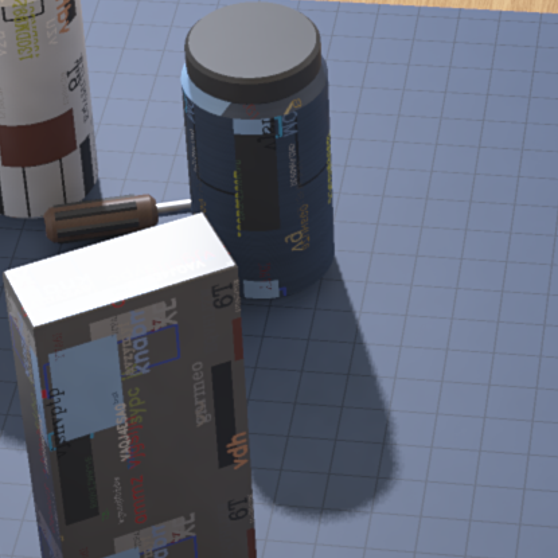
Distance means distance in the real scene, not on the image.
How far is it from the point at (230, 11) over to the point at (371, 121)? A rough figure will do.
17 cm

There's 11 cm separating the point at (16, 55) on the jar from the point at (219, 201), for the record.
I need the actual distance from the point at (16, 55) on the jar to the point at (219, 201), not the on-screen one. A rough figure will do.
11 cm

